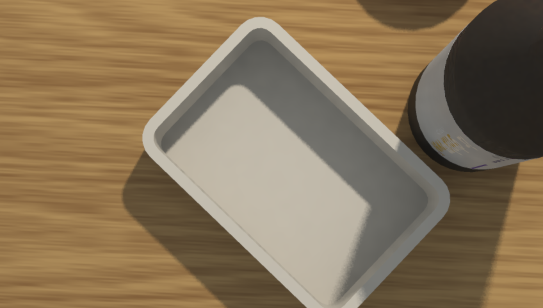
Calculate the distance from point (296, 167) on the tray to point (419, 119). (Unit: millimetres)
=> Roughly 86 mm.
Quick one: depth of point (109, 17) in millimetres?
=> About 719 mm.
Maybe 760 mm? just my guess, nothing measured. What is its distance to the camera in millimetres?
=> 719 mm or so.
